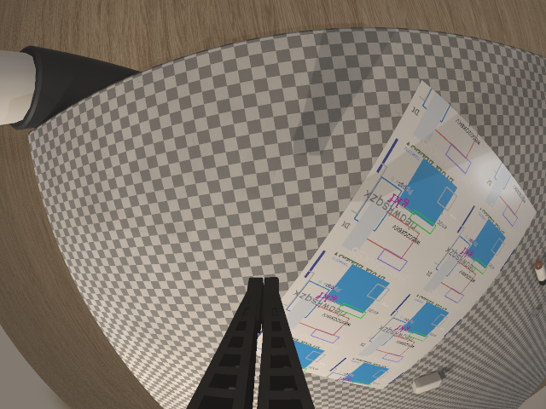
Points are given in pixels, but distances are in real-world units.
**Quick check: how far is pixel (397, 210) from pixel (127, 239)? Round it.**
approx. 9 in

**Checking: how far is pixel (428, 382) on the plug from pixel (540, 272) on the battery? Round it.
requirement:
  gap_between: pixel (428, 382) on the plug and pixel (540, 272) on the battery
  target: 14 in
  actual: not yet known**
approx. 8 in

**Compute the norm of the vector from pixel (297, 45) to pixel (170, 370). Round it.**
approx. 15 in

